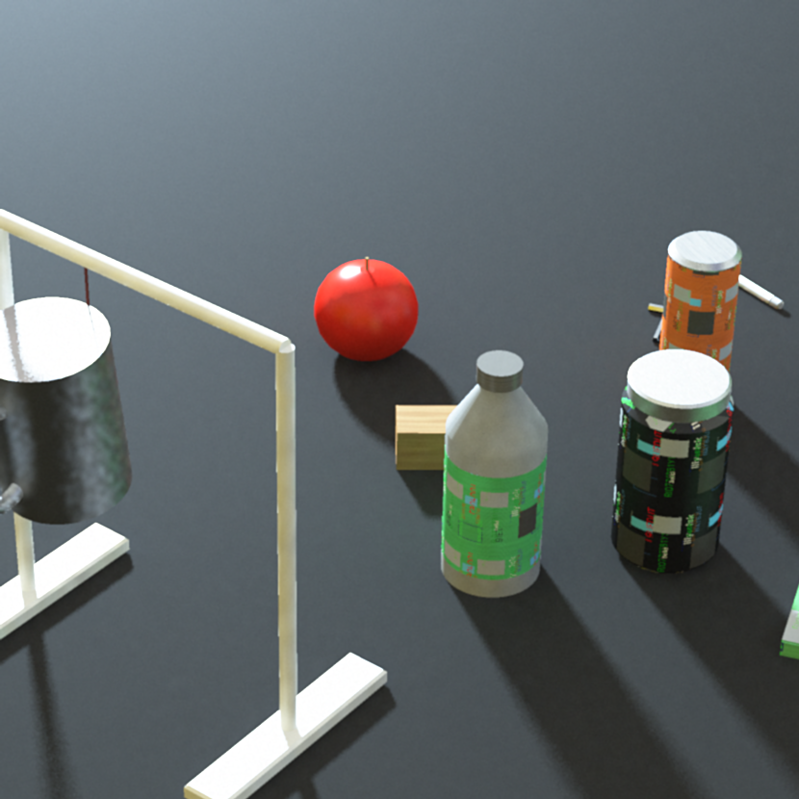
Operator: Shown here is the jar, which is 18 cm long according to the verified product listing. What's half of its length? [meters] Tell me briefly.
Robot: Going by the figure you gave, it's 0.09 m.
